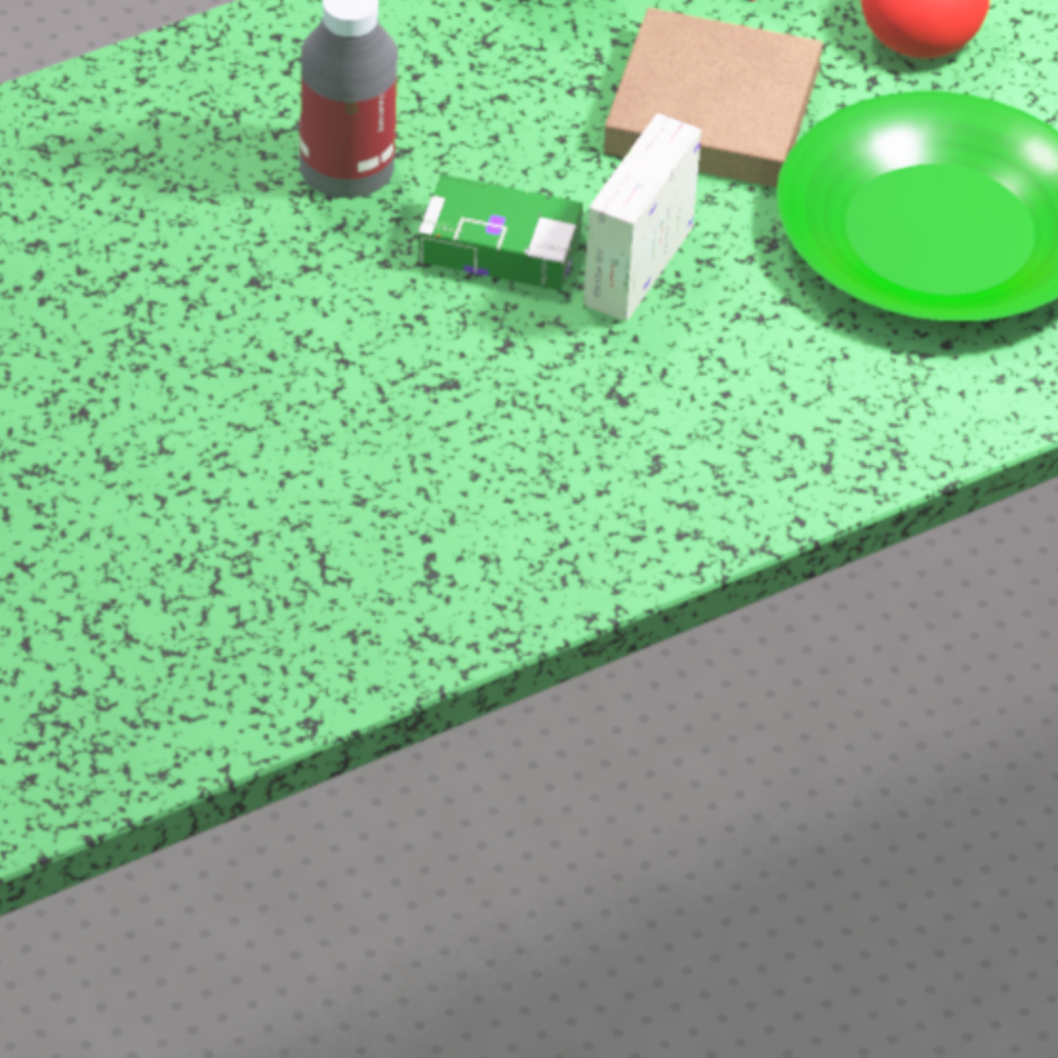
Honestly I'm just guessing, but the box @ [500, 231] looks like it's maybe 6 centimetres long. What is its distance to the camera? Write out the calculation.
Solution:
True size: about 8.5 cm
Edge pixels: (426, 217), (574, 247)
Size in pixels = sqrt((574 - 426)^2 + (247 - 217)^2) = 151 px
Focal length: about 5190 px
Distance = focal length * true size / size in pixels = 5190 * 8.5 / 151 = 292.2 cm
